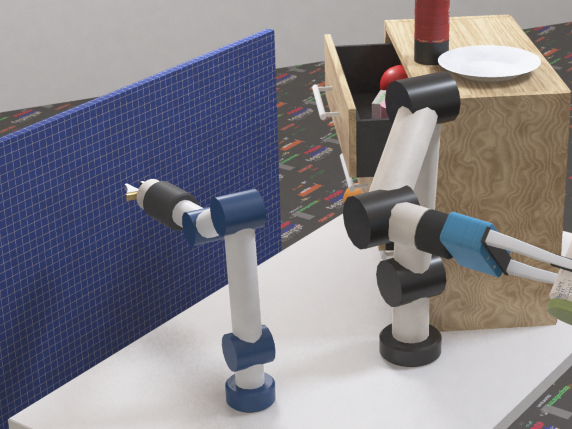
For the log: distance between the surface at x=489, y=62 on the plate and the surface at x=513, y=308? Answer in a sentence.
The direct distance between the surface at x=489, y=62 on the plate and the surface at x=513, y=308 works out to 0.42 metres.
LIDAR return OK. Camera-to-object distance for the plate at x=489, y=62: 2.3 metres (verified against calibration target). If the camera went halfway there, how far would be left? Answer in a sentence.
It works out to 1.15 metres.
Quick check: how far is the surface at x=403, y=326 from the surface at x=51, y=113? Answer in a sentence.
In the real scene, the surface at x=403, y=326 and the surface at x=51, y=113 are separated by 3.8 metres, point to point.
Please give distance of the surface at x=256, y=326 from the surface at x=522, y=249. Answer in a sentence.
A string stretched from the surface at x=256, y=326 to the surface at x=522, y=249 would measure 0.48 metres.
